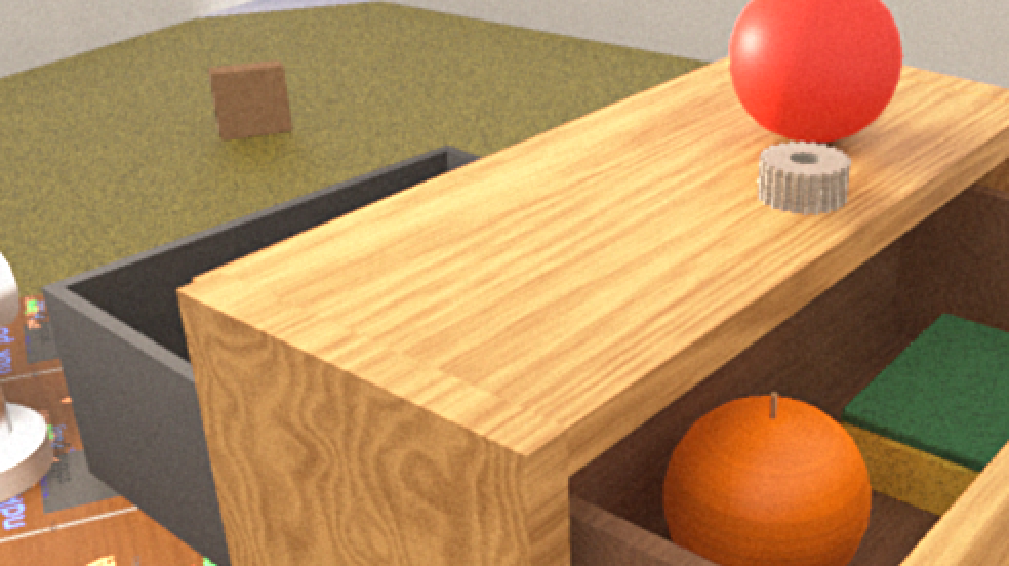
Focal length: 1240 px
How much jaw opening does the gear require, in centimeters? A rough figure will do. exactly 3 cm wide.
3 cm.
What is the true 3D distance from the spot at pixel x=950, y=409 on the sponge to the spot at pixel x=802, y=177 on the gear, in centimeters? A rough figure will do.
12 cm.
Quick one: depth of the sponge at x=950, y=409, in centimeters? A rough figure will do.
48 cm.
